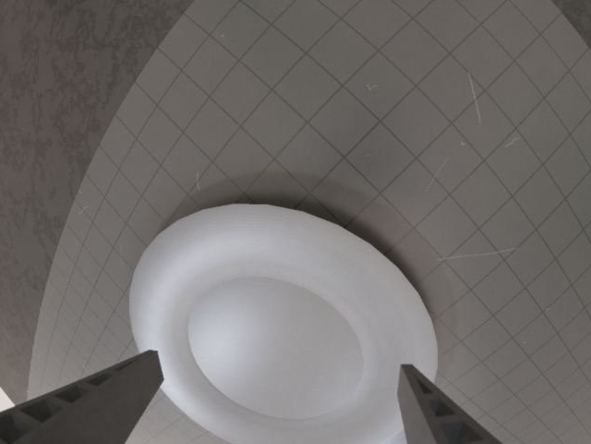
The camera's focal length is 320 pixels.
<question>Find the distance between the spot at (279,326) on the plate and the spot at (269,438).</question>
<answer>0.134 meters</answer>
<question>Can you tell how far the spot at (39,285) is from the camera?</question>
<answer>1.488 meters</answer>
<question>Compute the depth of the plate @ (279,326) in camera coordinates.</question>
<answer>0.227 meters</answer>
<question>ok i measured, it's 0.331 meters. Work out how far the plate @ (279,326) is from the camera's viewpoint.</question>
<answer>0.331 meters</answer>
